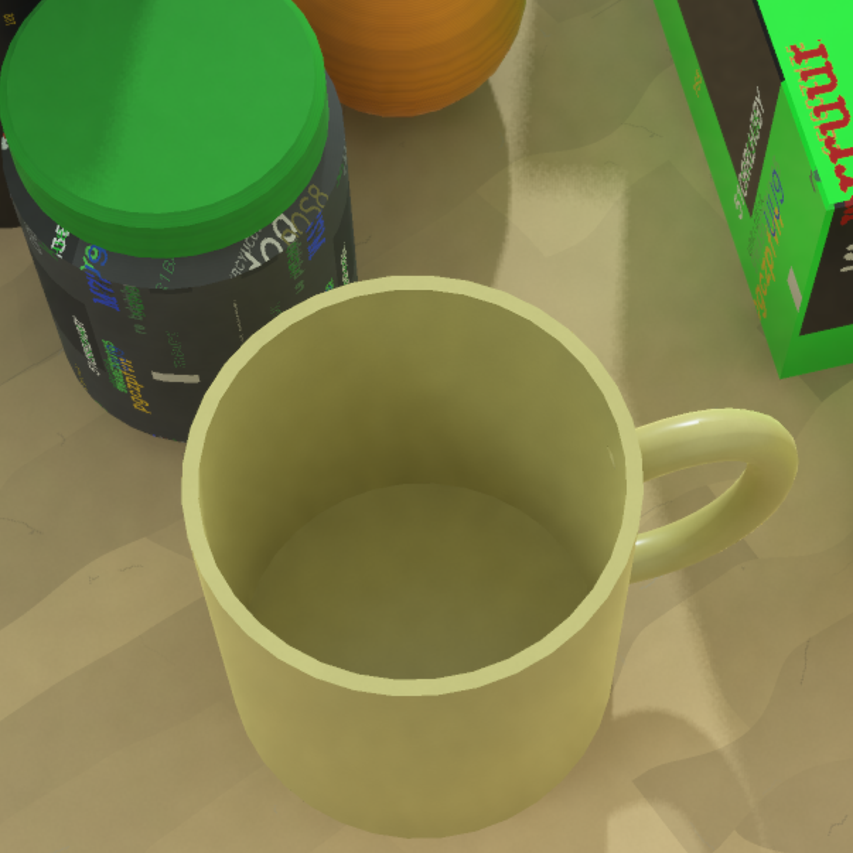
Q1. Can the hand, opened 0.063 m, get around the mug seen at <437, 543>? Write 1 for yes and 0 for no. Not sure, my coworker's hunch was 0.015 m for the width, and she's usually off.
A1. 0.

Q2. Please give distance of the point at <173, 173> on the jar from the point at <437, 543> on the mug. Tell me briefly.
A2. Roughly 0.109 m.

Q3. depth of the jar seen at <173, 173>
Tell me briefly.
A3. That's 0.429 m.

